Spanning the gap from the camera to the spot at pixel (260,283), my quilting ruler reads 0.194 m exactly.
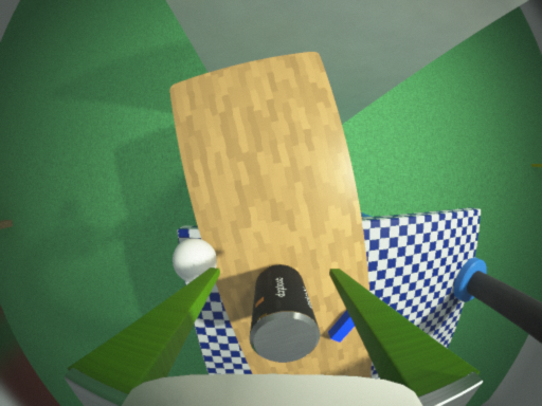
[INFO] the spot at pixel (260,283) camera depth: 0.194 m
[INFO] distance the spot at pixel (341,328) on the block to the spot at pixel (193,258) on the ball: 0.18 m
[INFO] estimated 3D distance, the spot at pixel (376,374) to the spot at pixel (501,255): 1.686 m
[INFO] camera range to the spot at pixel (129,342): 0.047 m
